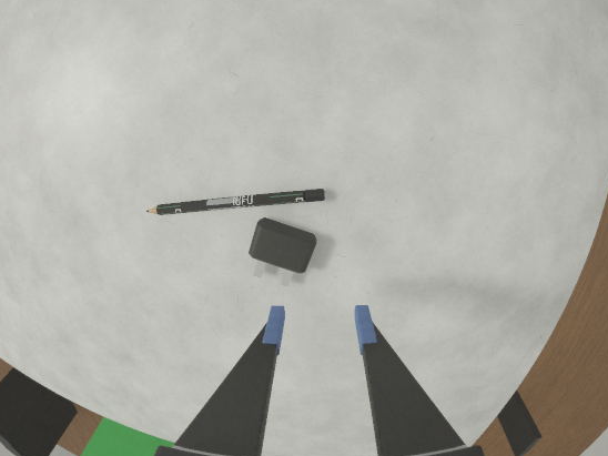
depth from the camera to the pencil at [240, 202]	21.2 cm
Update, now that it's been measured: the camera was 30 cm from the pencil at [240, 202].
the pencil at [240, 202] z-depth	30 cm
